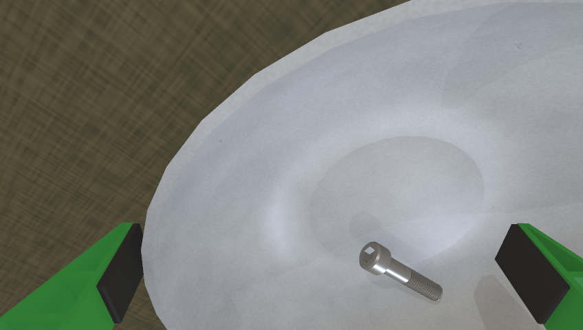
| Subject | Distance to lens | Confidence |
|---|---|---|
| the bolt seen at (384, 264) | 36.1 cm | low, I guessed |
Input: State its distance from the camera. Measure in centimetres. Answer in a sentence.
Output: I'd estimate 13.4 cm.
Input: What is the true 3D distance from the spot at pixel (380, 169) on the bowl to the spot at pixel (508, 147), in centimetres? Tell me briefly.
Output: approx 4.6 cm
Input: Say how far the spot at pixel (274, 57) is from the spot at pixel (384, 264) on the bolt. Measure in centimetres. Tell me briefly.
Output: Somewhere around 9.1 cm.
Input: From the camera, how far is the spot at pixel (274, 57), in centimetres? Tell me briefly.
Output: Somewhere near 10.6 cm.
